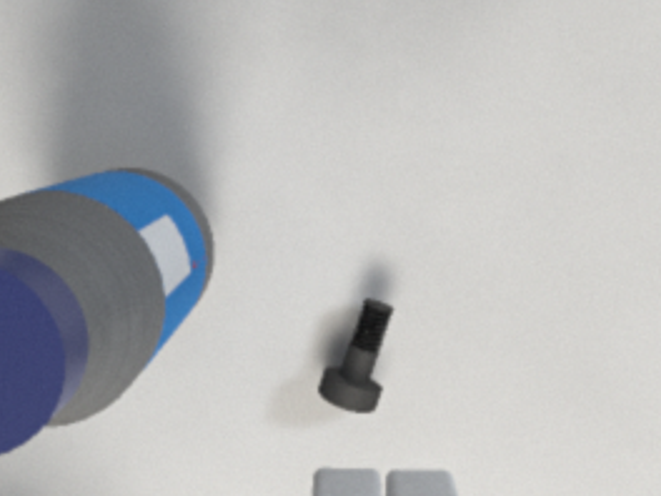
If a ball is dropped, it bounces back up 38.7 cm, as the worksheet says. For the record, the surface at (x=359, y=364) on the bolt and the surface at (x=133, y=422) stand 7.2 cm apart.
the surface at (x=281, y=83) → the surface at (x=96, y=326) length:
12.1 cm
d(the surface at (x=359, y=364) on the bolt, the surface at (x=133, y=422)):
7.2 cm
